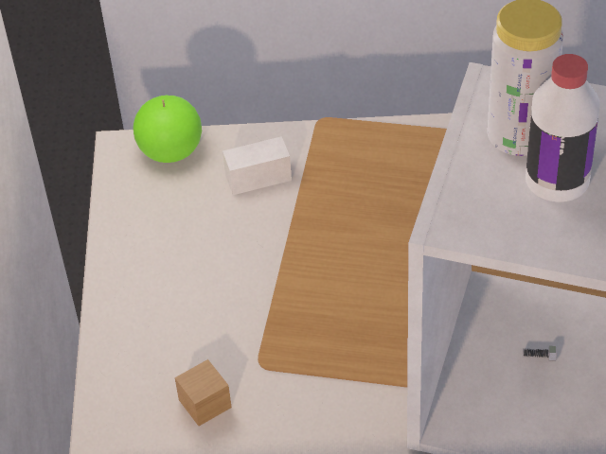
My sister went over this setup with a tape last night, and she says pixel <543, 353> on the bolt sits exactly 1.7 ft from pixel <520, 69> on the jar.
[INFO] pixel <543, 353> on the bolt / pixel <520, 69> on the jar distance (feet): 1.7
